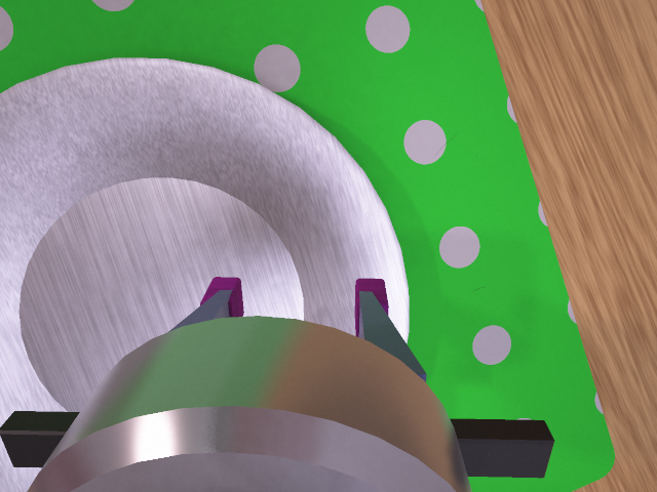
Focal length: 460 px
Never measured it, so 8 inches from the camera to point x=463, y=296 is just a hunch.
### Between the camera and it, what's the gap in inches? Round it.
9 inches

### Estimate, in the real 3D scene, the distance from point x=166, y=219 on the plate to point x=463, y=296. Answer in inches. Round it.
6 inches

